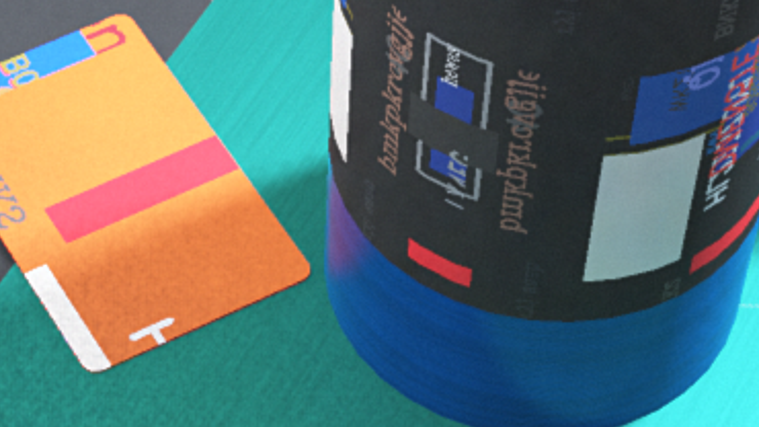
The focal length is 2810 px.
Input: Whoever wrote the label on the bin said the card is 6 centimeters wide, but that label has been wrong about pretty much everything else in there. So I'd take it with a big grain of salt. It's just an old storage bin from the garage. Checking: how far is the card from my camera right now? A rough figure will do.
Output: 61 centimeters.
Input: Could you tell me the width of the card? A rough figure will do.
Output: 5 centimeters.
